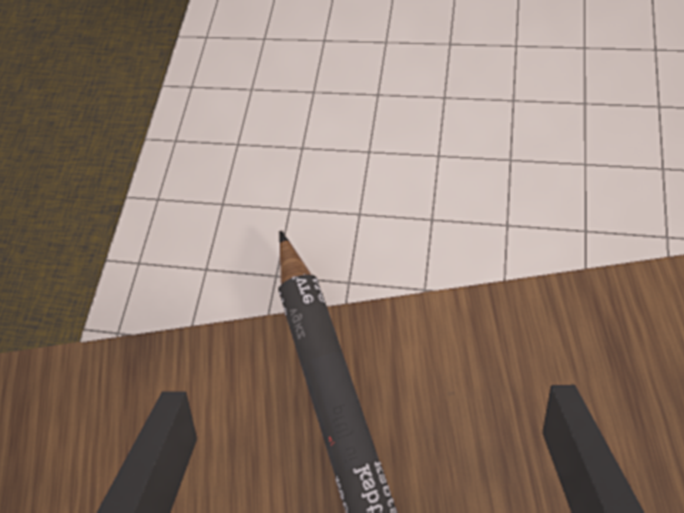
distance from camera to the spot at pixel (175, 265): 264 mm
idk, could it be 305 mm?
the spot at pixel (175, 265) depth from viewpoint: 264 mm
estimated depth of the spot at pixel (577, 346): 220 mm
